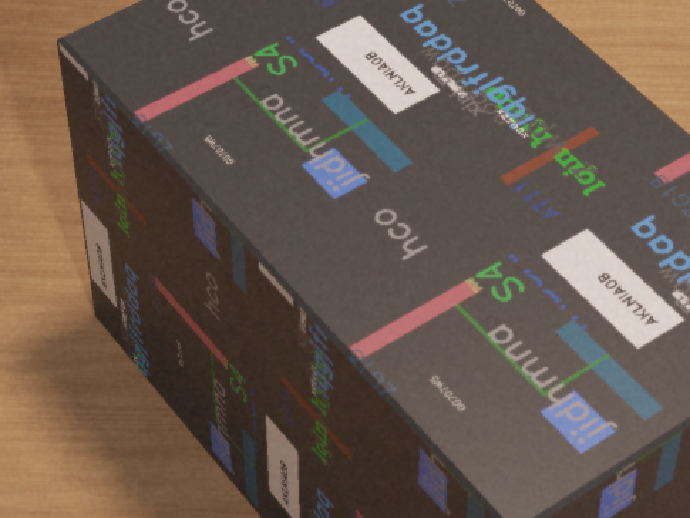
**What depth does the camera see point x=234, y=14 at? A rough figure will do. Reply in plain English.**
34 cm, roughly.

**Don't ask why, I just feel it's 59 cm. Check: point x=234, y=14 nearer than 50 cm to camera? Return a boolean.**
true

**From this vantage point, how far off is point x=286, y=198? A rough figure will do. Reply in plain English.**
About 32 cm.

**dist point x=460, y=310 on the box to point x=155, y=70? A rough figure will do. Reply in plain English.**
That's roughly 7 cm.

